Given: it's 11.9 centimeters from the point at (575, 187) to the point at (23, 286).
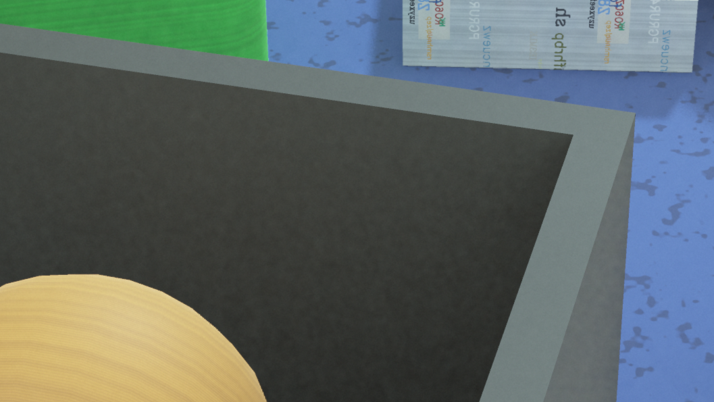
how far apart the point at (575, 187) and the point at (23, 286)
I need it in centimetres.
11.9

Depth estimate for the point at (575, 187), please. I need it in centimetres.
49.7

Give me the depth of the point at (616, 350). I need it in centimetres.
55.4

